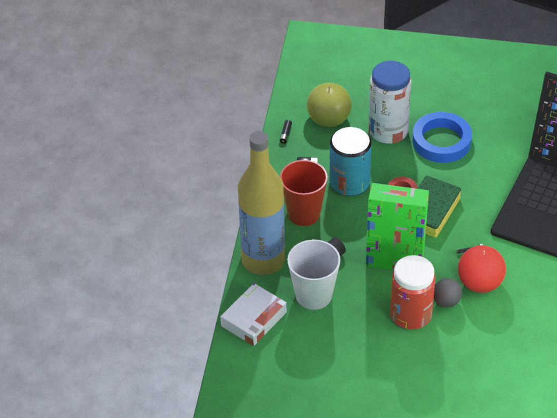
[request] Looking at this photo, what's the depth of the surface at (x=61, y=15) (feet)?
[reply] 14.2
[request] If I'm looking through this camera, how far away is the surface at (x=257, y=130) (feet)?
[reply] 13.2
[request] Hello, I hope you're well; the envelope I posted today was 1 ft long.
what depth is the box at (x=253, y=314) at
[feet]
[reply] 8.6
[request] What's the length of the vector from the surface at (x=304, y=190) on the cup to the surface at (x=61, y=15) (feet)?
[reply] 5.6
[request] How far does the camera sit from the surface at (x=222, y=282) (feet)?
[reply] 12.1
